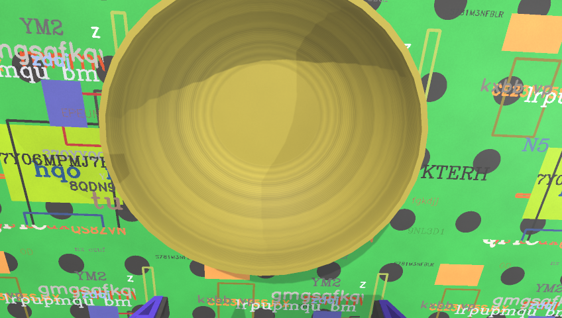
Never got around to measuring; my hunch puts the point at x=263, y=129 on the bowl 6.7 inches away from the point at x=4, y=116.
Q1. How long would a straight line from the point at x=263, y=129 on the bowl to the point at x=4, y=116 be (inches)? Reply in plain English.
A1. The distance is about 6.2 inches.

